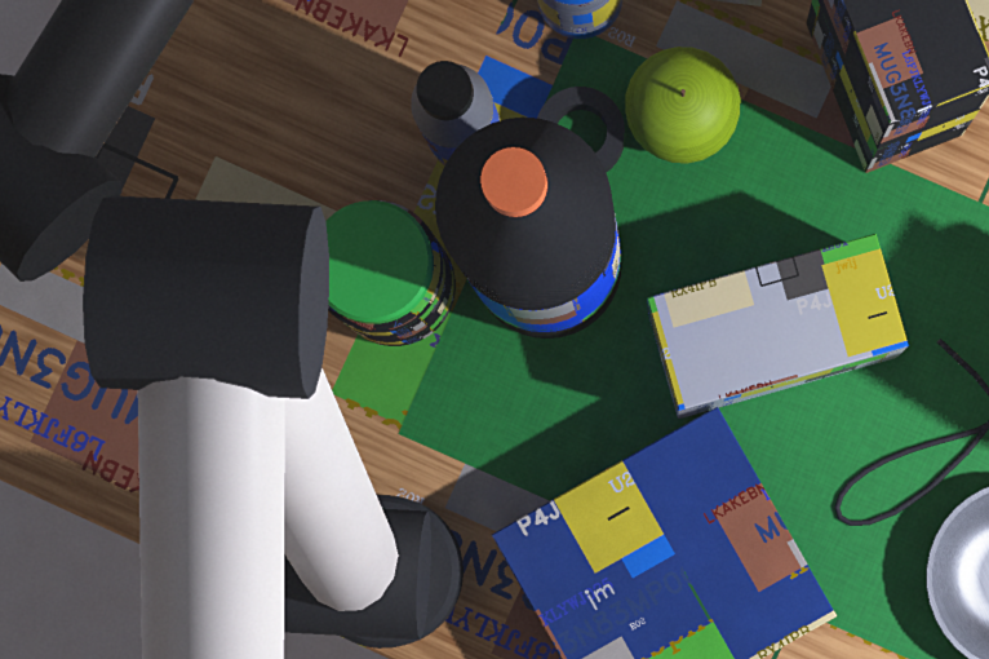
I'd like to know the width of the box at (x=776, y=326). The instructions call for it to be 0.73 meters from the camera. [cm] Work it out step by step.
Depth: about 134.6 cm
Edges: (760, 267), (794, 385)
Span in the image = sqrt((794 - 760)^2 + (385 - 267)^2) = 123 px
Focal length: about 2410 px
Physical span = depth * span in the image / focal length = 134.6 * 123 / 2410 = 6.9 cm
